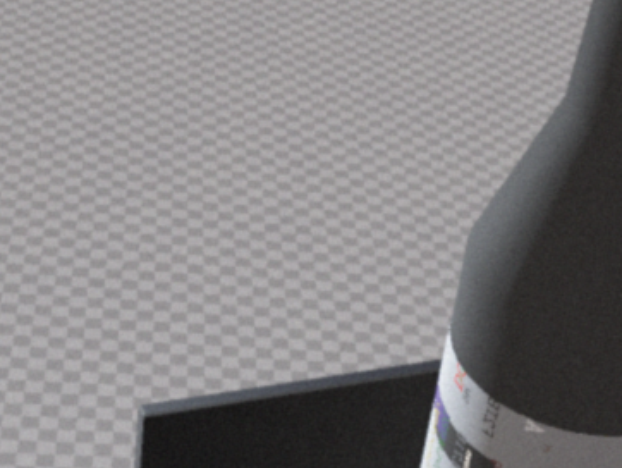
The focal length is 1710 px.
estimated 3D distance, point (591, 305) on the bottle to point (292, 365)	226.2 cm
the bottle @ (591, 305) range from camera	34.9 cm
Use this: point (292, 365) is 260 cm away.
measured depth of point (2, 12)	341.5 cm
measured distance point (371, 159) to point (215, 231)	38.9 cm
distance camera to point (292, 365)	260 cm
